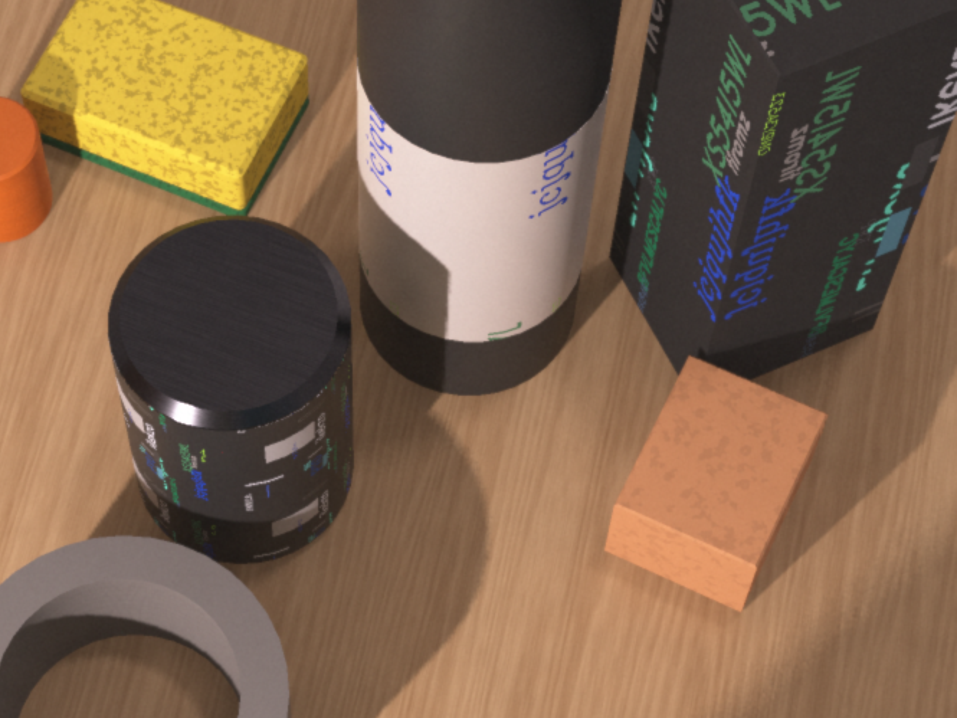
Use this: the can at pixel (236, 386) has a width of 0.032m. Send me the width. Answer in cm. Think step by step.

Actual size = 3.2 cm (your figure)
No estimate is needed, so the answer is 3.2 cm.
